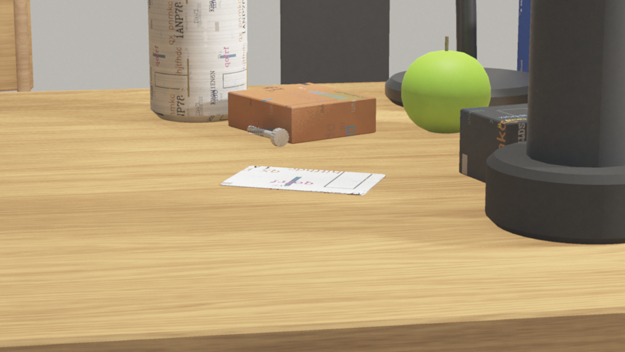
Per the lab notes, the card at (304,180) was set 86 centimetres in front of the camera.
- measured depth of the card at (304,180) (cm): 86
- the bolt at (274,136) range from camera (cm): 95.6
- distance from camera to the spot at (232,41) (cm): 103.9
